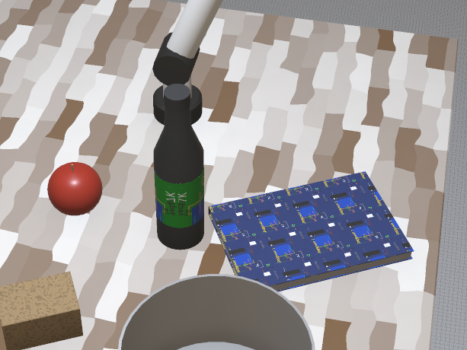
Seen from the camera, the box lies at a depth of 121 cm.
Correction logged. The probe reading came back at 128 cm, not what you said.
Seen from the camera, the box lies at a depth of 128 cm.
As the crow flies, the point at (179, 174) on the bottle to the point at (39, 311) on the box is 24 cm.
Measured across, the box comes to 9 cm.
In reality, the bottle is 6 cm wide.
